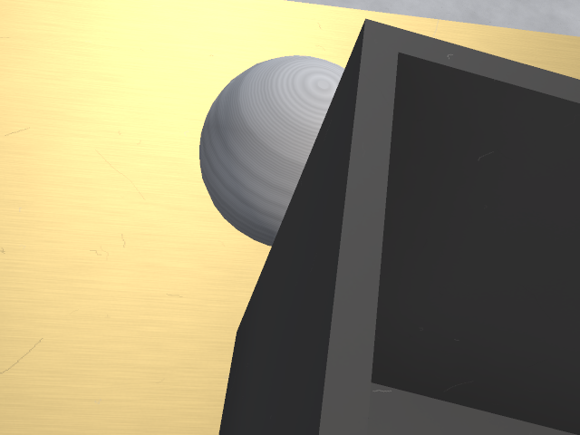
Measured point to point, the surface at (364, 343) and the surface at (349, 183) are 3.6 centimeters apart.
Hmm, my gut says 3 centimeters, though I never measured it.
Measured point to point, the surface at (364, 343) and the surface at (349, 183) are 3.6 centimeters apart.
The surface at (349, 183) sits 23.3 centimeters from the camera.
